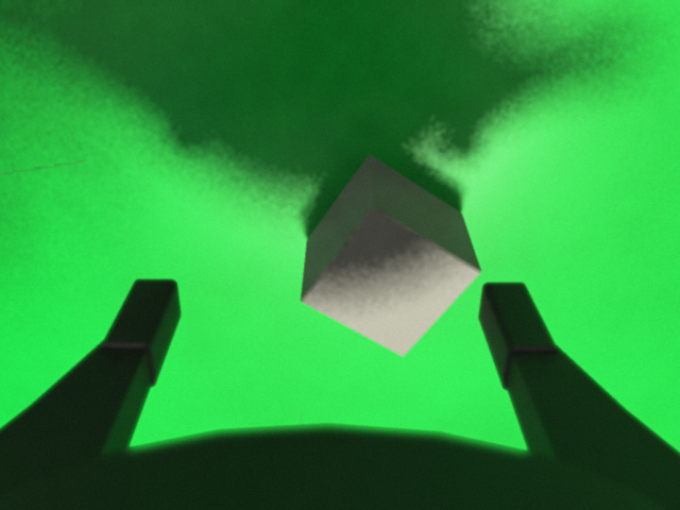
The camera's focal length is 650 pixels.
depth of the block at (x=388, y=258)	145 millimetres
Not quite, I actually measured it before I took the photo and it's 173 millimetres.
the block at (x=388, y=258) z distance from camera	173 millimetres
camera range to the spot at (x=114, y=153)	196 millimetres
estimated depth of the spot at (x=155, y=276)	219 millimetres
